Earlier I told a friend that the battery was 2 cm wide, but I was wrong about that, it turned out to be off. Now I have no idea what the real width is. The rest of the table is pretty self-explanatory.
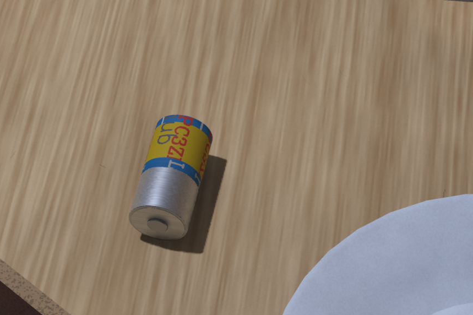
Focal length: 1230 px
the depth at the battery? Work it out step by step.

Real span ~ 2.5 cm
Edge pixels: (143, 168), (199, 185)
Span in the image = sqrt((199 - 143)**2 + (185 - 168)**2) = 59 px
Distance = focal length * real span / span in the image = 1230 * 2.5 / 59 = 52.1 cm
